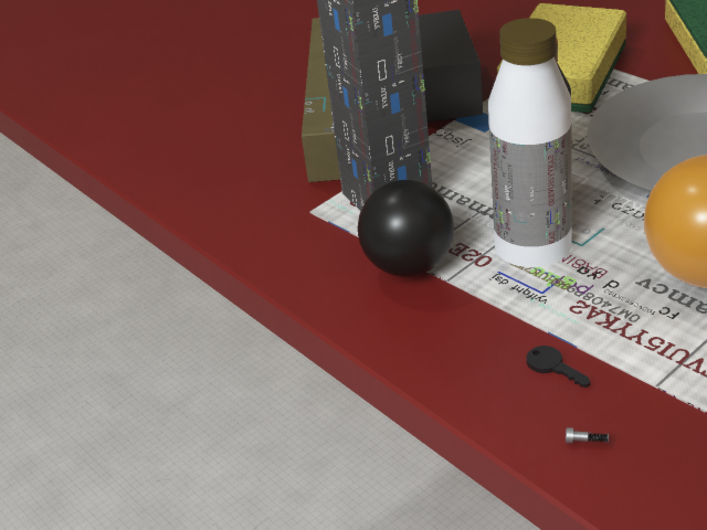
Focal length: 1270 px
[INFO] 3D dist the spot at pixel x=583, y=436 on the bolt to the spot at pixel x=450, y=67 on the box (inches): 13
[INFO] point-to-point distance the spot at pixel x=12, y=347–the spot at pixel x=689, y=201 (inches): 56.1
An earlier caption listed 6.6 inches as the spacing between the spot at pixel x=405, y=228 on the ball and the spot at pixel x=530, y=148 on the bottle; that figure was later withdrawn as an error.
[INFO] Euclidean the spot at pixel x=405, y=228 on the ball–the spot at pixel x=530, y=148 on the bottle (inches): 3.2
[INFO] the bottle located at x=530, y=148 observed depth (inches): 27.6
